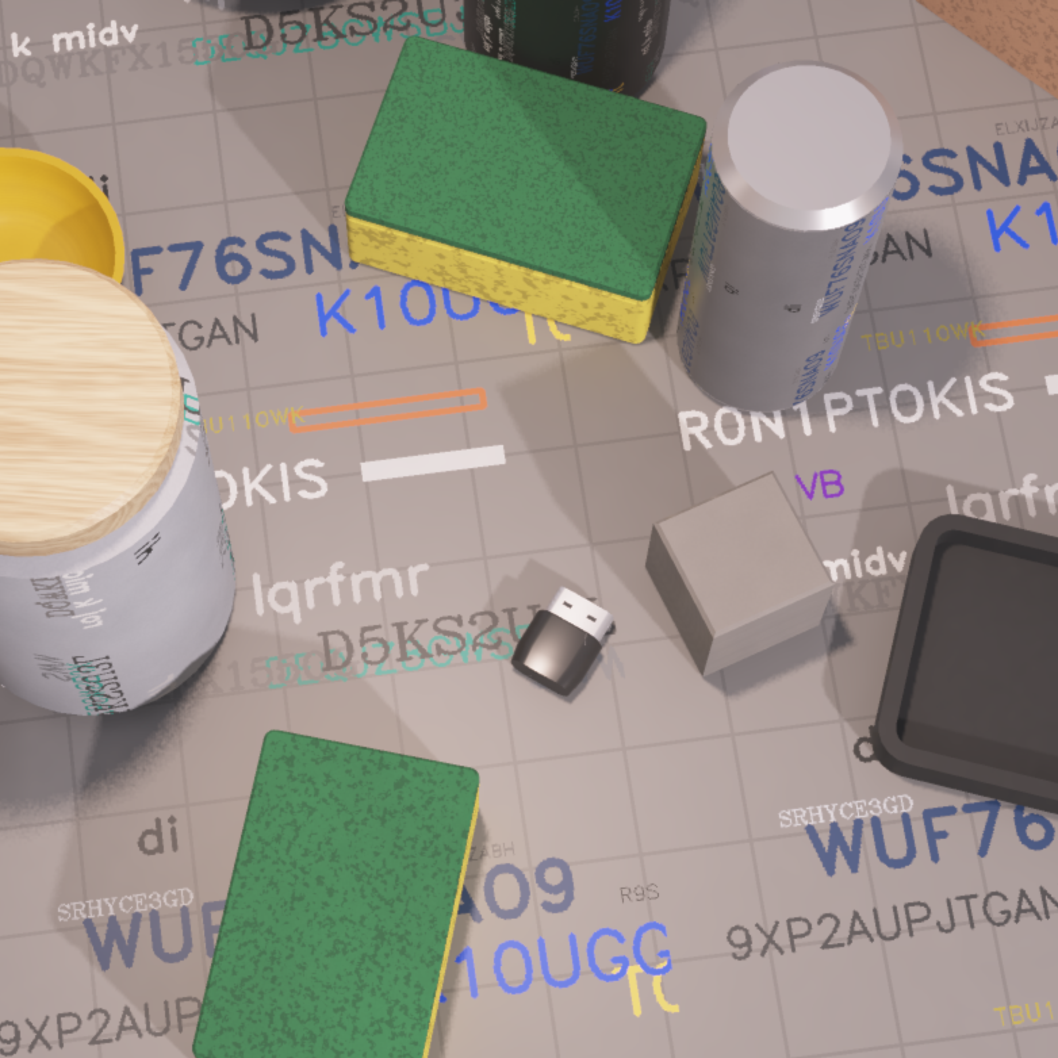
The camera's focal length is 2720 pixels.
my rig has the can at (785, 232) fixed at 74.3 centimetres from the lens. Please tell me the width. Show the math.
Distance from the camera = 74.3 cm (as stated)
Edges: (698, 208), (869, 263)
Size in the image = sqrt((869 - 698)**2 + (263 - 208)**2) = 180 px
Actual size = distance from the camera * size in the image / focal length = 74.3 * 180 / 2720 = 4.9 cm
